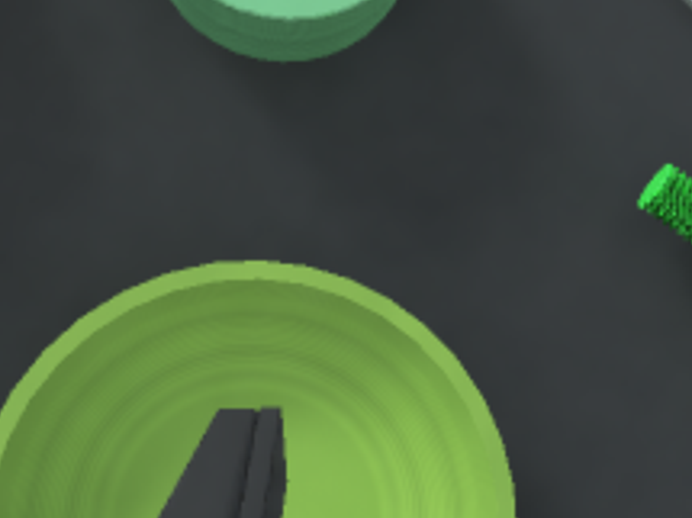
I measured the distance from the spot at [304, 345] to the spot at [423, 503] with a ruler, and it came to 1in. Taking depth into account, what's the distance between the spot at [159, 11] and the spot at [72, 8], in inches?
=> 0.5in
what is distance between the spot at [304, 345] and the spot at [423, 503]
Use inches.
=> 1in
